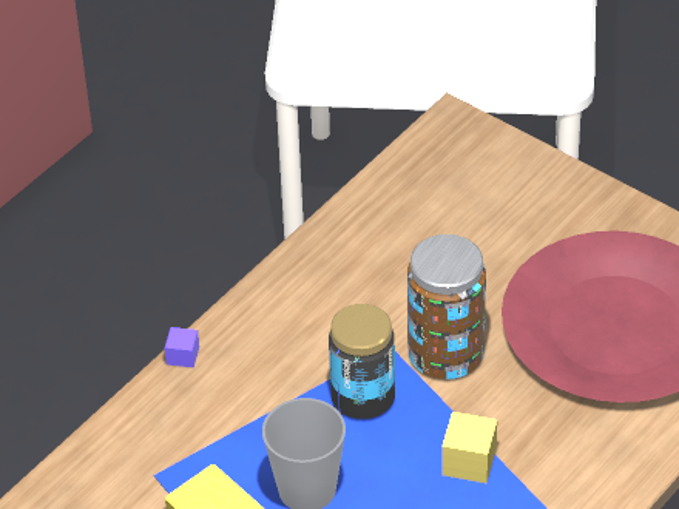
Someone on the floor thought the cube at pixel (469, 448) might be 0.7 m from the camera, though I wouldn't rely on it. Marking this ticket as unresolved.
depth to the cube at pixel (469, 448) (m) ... 2.7
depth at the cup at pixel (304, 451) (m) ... 2.7
